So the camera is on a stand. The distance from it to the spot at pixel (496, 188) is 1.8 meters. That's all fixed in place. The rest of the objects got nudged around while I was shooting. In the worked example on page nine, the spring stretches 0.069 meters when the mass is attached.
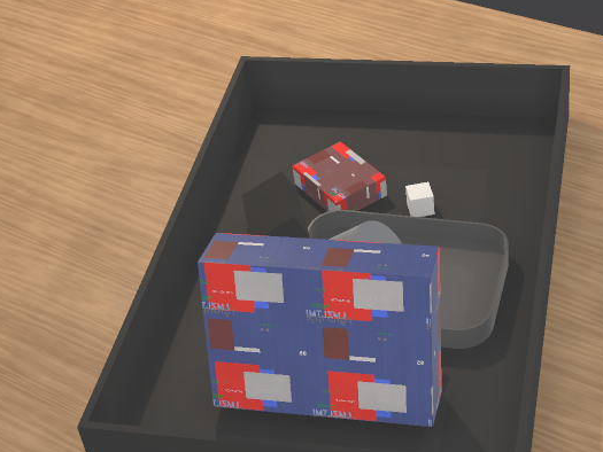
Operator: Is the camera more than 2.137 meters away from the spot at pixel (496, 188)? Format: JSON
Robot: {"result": false}
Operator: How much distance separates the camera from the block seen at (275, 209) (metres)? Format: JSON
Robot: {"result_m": 1.724}
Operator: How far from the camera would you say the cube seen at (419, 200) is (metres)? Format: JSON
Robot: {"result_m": 1.755}
